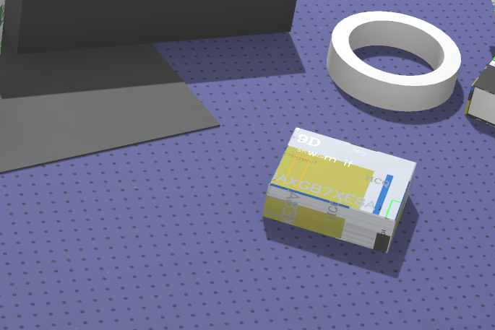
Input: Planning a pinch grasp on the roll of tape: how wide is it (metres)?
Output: Probably around 0.1 m.
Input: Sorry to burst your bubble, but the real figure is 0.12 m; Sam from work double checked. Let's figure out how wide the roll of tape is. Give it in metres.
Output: 0.12 m
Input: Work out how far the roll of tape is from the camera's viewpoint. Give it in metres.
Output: It's 1.66 m away.
